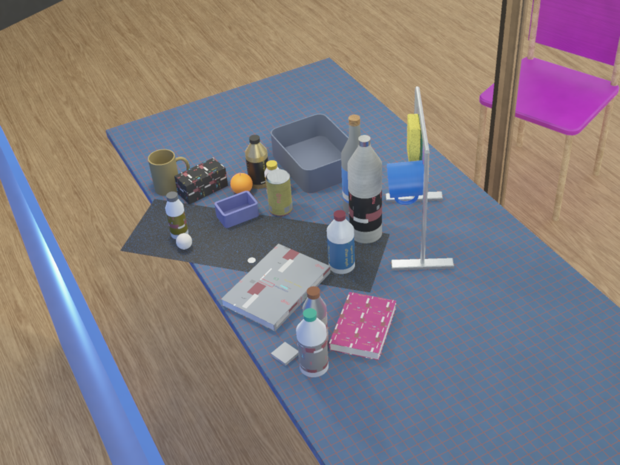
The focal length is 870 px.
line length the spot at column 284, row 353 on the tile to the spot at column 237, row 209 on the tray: 0.6 m
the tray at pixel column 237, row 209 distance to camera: 2.5 m
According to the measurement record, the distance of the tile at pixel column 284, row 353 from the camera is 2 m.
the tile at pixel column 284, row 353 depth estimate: 2 m
